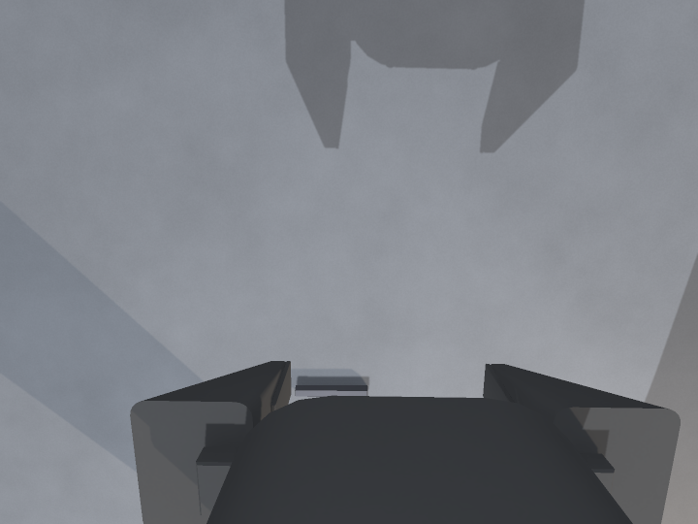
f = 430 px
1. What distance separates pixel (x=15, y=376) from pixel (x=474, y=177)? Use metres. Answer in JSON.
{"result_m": 0.268}
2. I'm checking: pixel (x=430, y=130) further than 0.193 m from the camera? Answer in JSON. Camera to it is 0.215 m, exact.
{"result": true}
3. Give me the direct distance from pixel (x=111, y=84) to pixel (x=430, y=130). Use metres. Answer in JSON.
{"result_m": 0.162}
